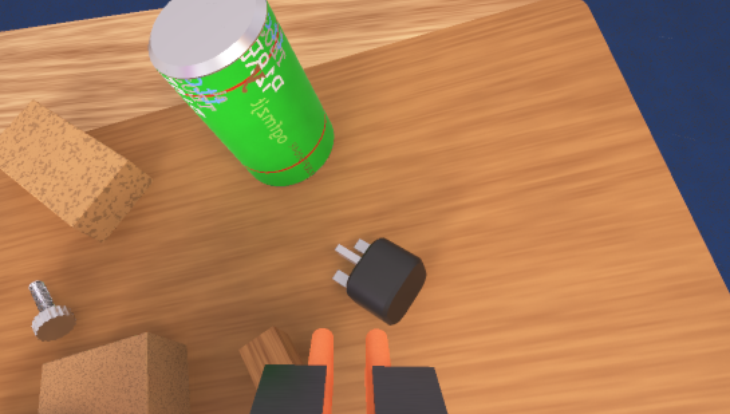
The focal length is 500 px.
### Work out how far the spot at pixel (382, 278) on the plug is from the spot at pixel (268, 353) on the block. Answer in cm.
~7.5 cm.

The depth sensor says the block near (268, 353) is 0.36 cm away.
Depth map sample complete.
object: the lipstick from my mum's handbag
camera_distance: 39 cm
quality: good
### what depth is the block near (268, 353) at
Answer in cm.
That 0.36 cm doesn't fit this picture. I'd estimate 26.8 cm.

